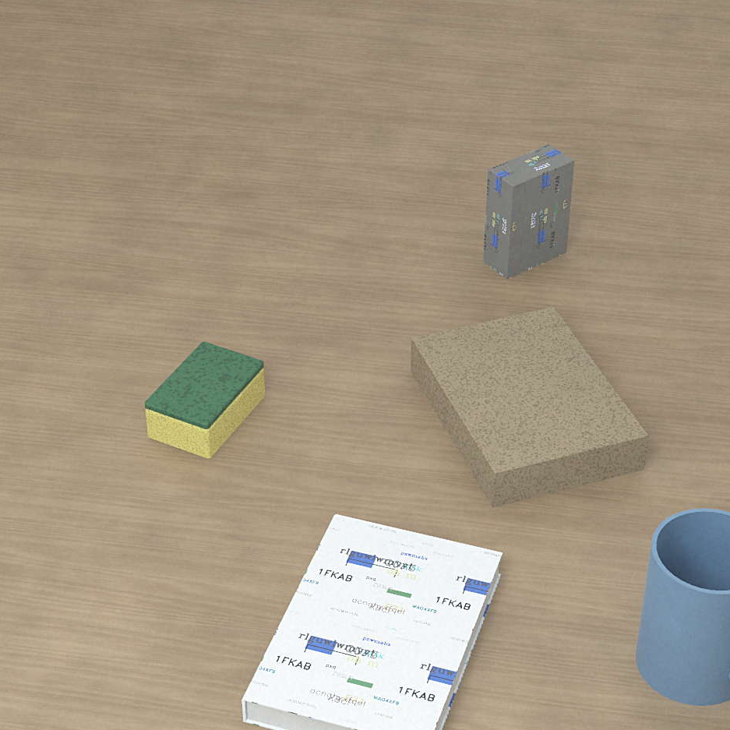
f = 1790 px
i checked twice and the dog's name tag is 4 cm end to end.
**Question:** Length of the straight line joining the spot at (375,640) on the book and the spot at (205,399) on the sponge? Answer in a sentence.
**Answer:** The distance is about 26.2 cm.

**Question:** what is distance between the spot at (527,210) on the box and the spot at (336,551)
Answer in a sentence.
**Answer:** It comes to 39.4 cm.

